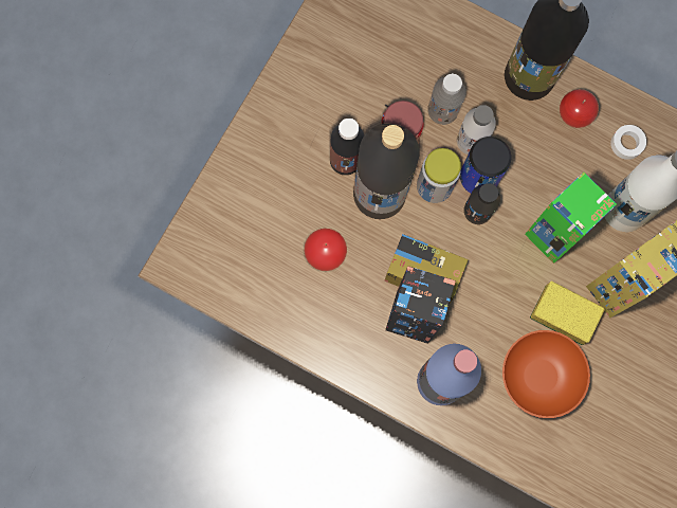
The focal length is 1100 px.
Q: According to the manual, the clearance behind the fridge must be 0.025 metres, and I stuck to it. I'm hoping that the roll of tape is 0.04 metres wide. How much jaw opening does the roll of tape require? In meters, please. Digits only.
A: 0.06
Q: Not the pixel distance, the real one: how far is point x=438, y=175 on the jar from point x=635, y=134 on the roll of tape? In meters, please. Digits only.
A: 0.38
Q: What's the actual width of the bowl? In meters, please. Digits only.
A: 0.14
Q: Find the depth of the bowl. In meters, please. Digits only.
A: 1.77
